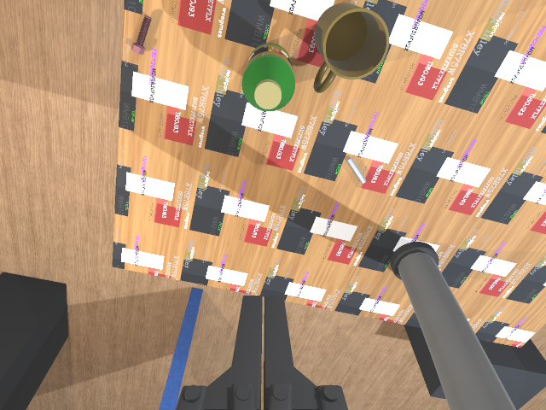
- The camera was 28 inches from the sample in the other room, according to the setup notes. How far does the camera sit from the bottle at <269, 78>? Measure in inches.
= 15.9
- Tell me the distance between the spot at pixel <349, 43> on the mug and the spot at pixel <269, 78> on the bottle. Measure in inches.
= 6.8
